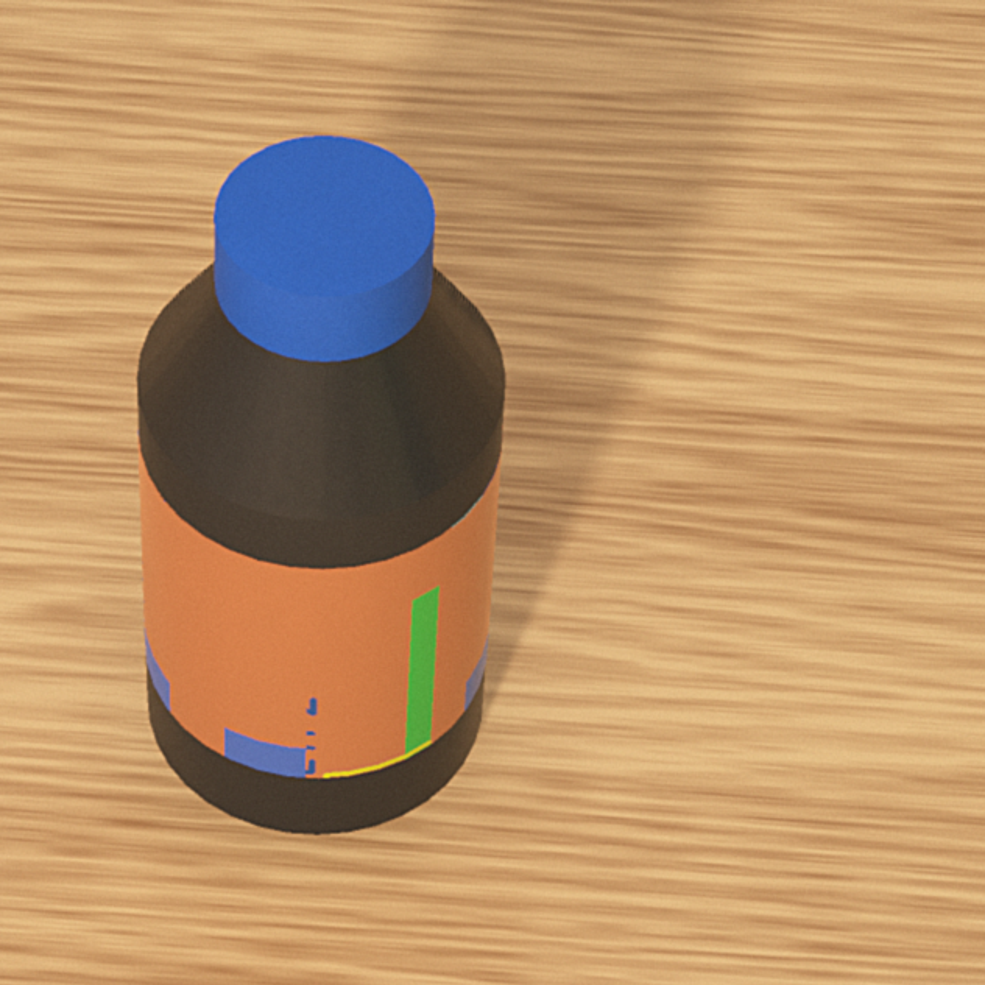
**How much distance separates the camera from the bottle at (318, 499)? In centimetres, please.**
56.8 cm

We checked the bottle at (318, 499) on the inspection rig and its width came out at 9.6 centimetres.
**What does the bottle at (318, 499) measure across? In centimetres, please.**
9.6 cm

